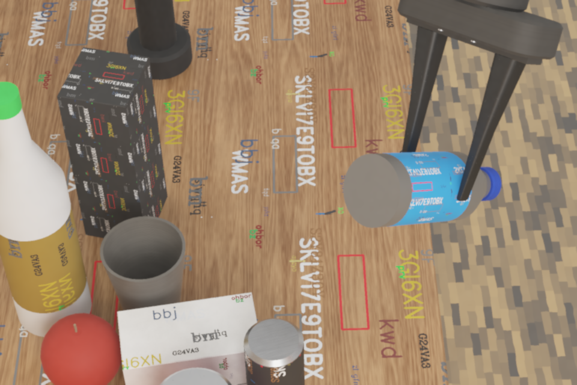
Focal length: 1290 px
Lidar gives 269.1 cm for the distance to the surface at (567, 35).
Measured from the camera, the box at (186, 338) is 121.5 cm away.
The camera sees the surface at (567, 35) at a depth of 269.1 cm.
